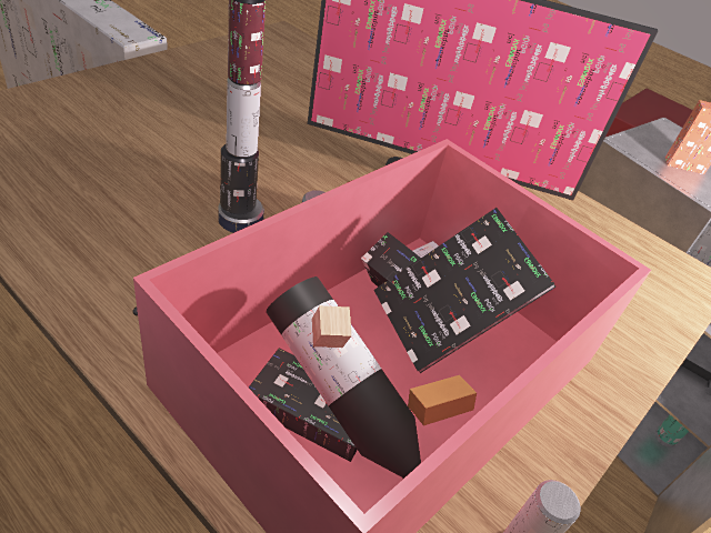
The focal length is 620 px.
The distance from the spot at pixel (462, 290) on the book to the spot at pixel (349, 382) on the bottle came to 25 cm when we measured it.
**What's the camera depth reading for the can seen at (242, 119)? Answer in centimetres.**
About 101.3 cm.

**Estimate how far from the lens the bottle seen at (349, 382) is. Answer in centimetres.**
About 80.6 cm.

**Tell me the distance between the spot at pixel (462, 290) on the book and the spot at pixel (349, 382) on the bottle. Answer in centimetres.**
25 cm.

